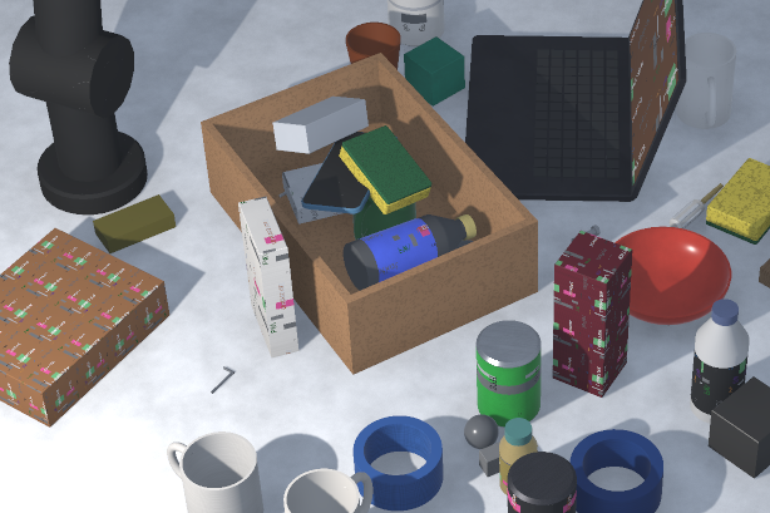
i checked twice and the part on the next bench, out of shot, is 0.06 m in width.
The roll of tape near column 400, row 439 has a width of 0.1 m.
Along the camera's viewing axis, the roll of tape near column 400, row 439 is 2.39 m out.
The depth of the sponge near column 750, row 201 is 2.66 m.
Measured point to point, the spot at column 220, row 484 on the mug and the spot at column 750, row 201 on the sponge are 0.77 m apart.
